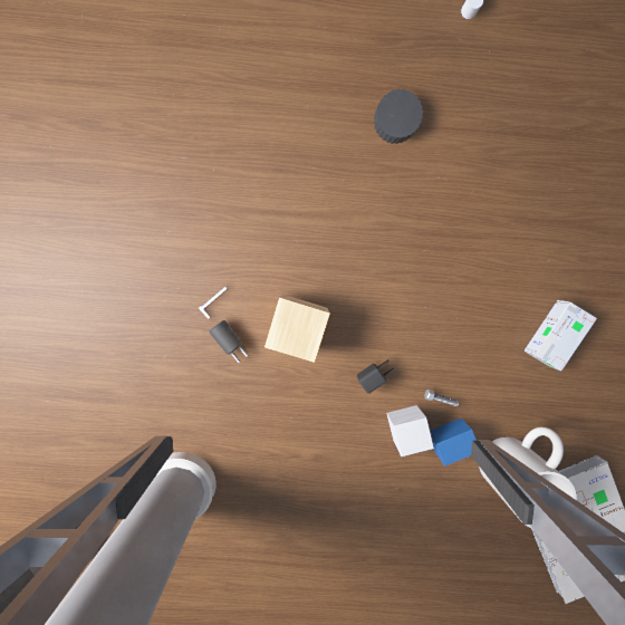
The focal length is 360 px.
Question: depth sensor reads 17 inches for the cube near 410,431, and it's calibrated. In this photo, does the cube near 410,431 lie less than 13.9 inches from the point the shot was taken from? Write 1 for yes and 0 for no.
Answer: 0

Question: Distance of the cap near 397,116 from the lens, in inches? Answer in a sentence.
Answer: That's 16.1 inches.

